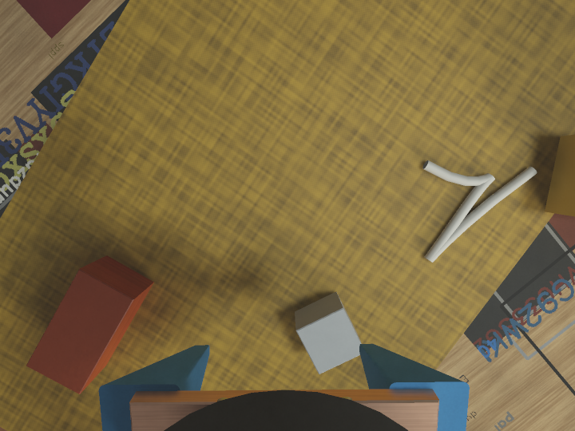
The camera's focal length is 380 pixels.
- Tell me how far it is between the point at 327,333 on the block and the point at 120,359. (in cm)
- about 14.8 cm
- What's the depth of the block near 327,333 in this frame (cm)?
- about 23.1 cm
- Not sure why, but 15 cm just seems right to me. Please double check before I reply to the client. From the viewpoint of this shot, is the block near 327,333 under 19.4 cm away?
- no
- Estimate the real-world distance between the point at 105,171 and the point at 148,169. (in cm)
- about 2.8 cm
